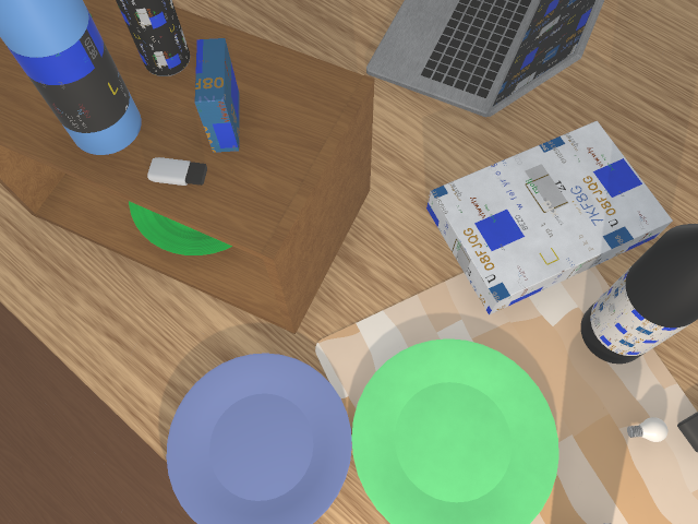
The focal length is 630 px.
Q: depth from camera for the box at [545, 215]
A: 86.4 cm.
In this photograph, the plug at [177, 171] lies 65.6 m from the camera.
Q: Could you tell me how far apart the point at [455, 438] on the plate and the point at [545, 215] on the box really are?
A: 32.2 cm.
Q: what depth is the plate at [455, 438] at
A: 79.5 cm.
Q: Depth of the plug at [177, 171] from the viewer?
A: Roughly 65.6 cm. The 65.6 m figure must have the wrong number or unit.
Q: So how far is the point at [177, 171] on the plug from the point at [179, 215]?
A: 4.6 cm.
